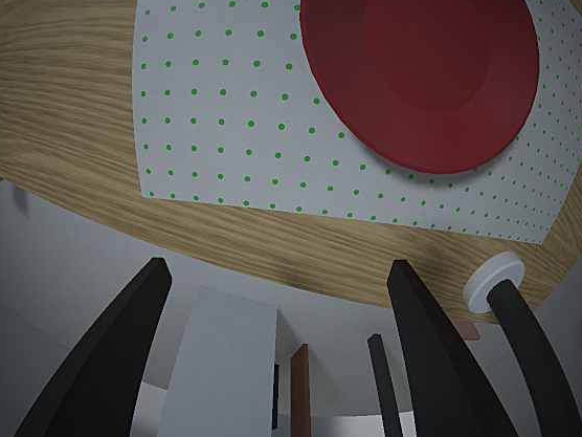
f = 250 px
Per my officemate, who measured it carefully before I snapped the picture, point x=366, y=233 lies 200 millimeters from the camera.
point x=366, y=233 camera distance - 200 millimeters
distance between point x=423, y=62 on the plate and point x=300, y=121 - 92 millimeters
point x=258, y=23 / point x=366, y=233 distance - 174 millimeters
